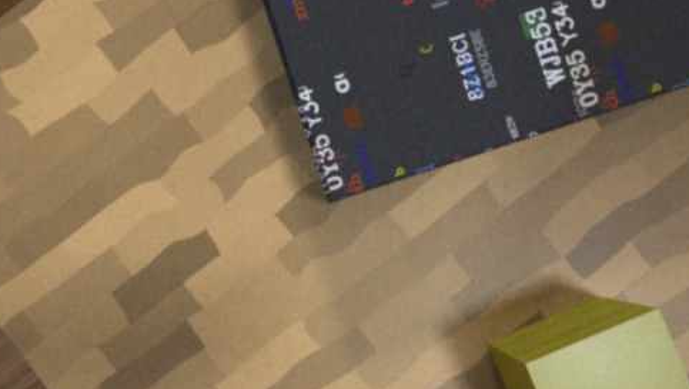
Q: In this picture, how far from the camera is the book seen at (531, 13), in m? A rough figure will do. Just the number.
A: 0.25
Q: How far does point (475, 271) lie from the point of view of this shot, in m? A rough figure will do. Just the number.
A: 0.27
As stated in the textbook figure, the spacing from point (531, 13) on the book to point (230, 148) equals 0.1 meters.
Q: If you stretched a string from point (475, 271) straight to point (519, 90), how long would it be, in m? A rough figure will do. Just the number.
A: 0.06
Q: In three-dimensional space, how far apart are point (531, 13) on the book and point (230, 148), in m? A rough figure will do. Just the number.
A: 0.1
